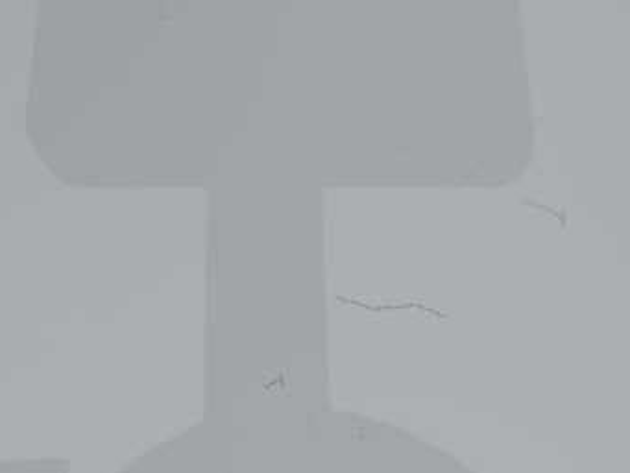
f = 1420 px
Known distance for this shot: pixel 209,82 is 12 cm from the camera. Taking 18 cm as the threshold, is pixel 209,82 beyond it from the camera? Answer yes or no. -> no
